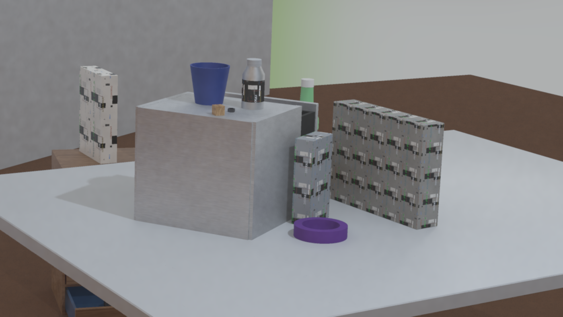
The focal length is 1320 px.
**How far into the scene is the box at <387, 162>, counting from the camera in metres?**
2.75

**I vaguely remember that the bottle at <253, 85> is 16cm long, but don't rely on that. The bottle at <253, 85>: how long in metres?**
0.1

